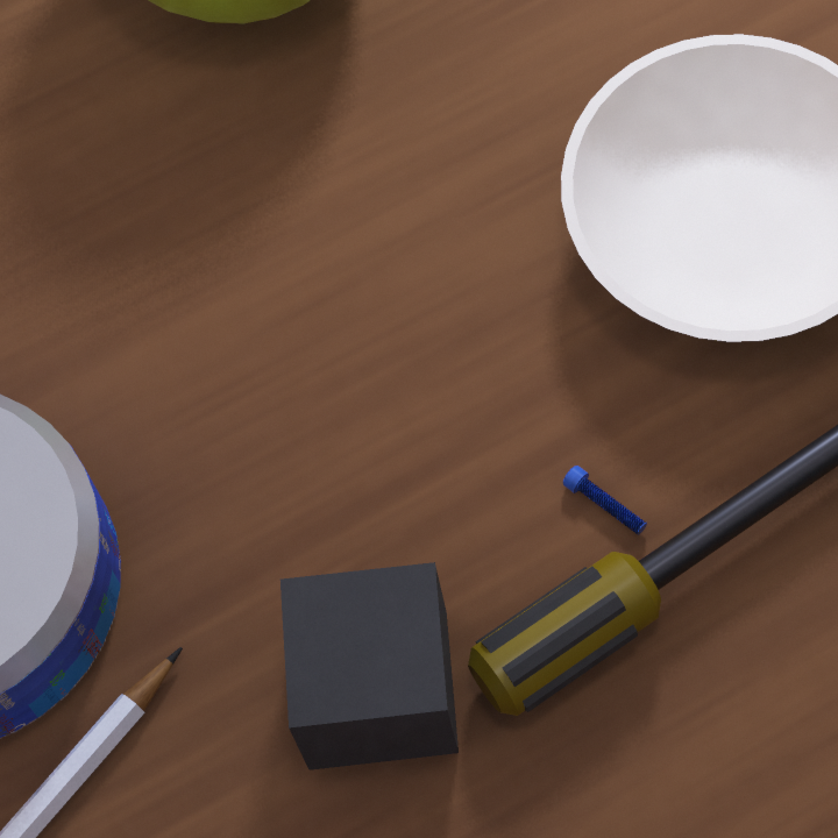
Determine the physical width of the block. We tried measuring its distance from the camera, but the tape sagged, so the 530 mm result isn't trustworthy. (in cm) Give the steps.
Distance from the camera ≈ 56.3 cm
Edge pixels: (287, 675), (450, 657)
Size in the image = √((450 − 287)² + (675 − 657)²) = 164 px
Focal length ≈ 2450 px
Real size = distance from the camera × size in the image ÷ focal length = 56.3 × 164 ÷ 2450 = 3.8 cm
